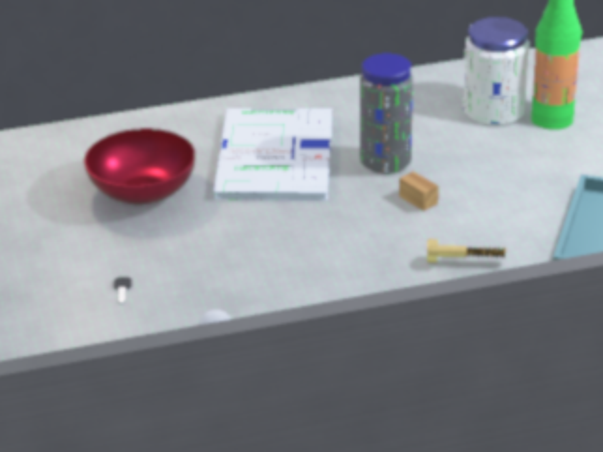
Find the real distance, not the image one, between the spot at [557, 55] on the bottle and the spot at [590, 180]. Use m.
~0.19 meters
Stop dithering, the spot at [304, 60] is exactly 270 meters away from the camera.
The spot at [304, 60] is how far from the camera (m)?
I think there's been a mix-up: it looks like 4.41 meters, not 270 meters.
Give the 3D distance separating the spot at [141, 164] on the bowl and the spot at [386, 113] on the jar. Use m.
~0.34 meters
